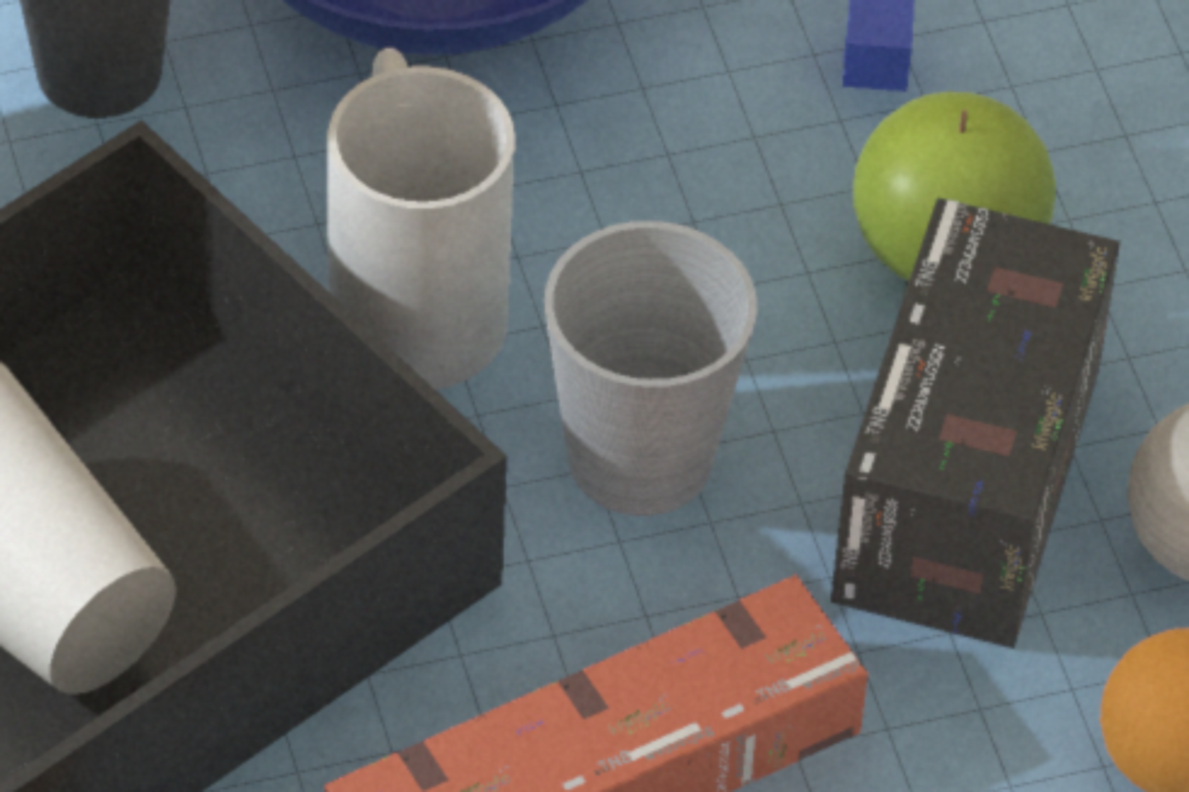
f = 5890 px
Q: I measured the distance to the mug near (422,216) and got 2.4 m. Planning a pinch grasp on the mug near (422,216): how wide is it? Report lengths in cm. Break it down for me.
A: Distance from the camera ≈ 240.0 cm (given)
Edges: (330, 219), (509, 219)
Size in the image = 509 - 330 = 179 px
Actual size = distance from the camera × size in the image / focal length = 240.0 × 179 / 5890 = 7.3 cm
